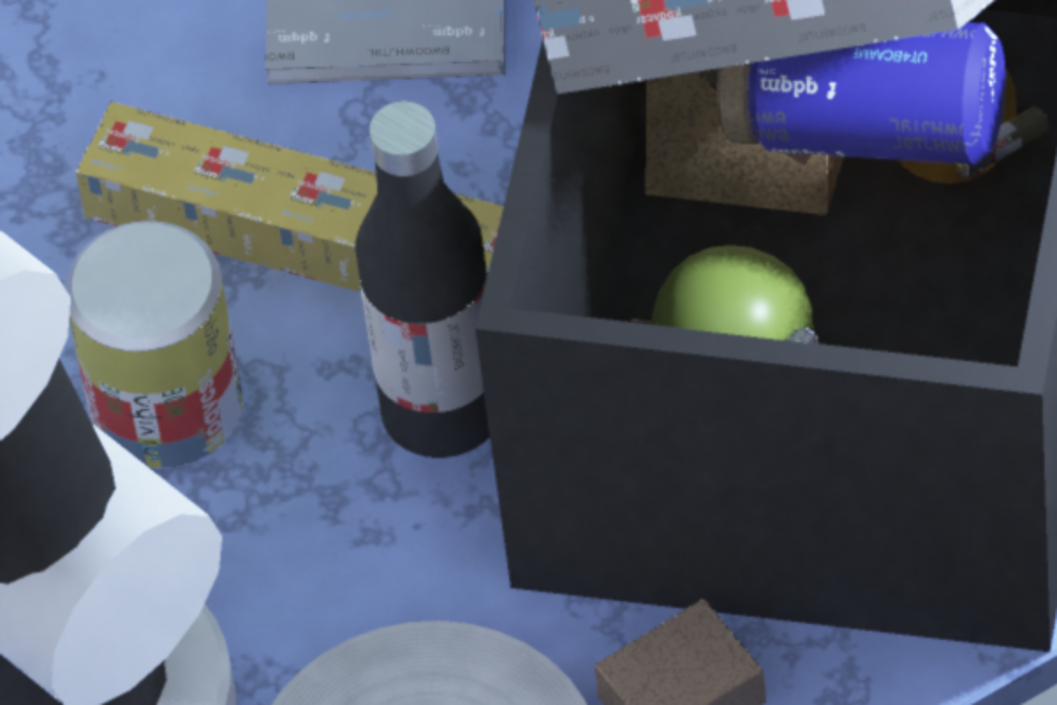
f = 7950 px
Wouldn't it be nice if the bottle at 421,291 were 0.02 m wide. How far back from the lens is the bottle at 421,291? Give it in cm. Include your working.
Physical size: about 5.8 cm
Edges: (362, 288), (486, 270)
Size in the image = sqrt((486 - 362)^2 + (288 - 270)^2) = 125 px
Distance from the camera = focal length * physical size / size in the image = 7950 * 5.8 / 125 = 368.9 cm
